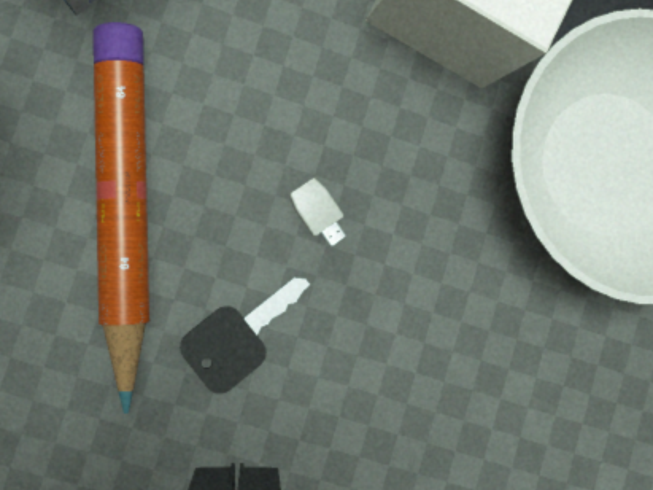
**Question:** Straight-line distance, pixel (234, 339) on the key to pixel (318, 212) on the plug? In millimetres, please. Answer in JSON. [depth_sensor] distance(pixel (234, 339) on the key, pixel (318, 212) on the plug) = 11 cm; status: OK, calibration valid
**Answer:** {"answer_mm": 110}

